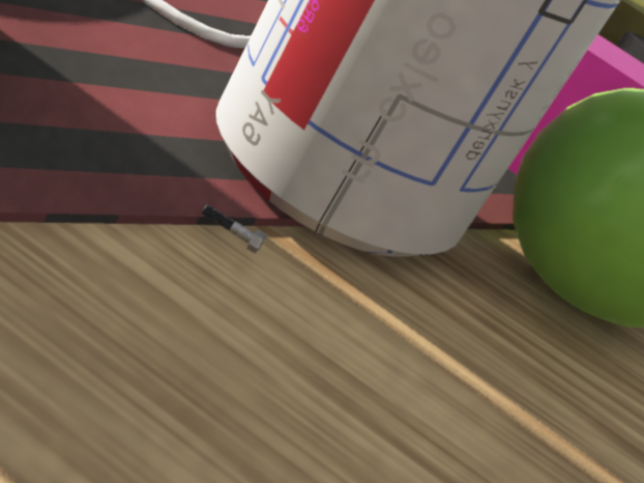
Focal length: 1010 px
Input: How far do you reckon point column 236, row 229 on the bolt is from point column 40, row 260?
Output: 53 mm
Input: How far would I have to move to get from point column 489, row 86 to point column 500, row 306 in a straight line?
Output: 73 mm
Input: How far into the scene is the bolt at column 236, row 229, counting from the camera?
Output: 243 mm
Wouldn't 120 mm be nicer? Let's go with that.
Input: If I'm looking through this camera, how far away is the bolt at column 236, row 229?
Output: 243 mm
